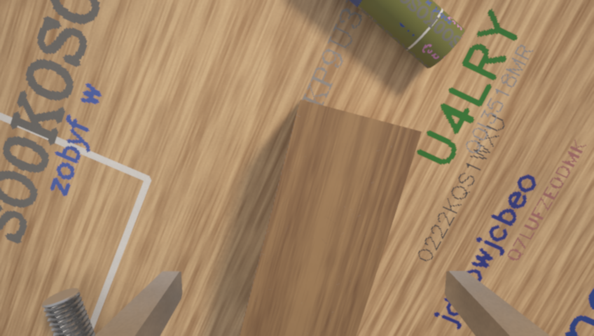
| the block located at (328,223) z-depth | 139 millimeters. |
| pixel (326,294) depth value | 144 millimeters. |
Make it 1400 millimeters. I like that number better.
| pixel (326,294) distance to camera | 144 millimeters. |
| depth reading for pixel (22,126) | 172 millimeters. |
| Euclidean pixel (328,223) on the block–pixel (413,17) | 90 millimeters. |
